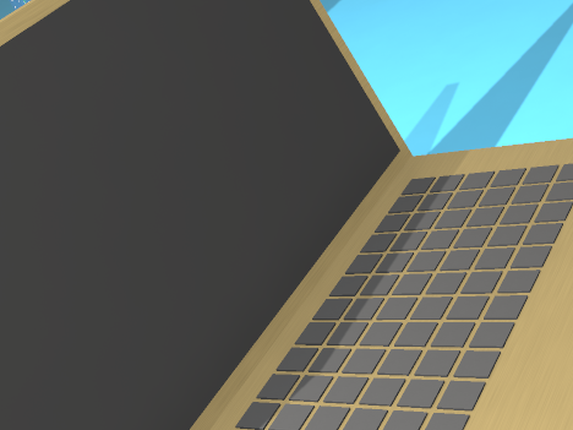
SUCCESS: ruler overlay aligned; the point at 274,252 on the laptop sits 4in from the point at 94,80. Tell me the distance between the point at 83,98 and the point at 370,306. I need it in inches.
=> 5.3
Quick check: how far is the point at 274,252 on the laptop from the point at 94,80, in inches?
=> 4
